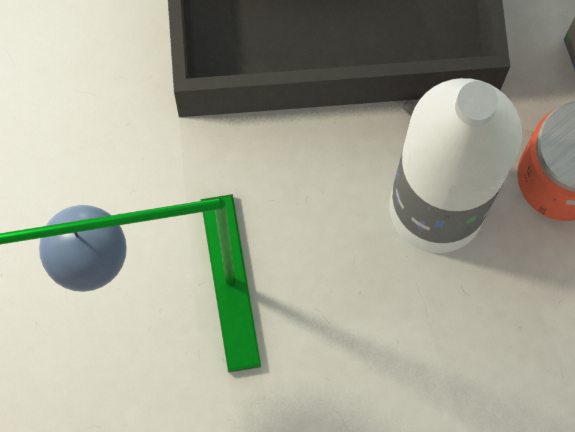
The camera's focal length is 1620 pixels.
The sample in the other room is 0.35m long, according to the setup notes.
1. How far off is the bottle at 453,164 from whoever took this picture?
Roughly 1.24m.
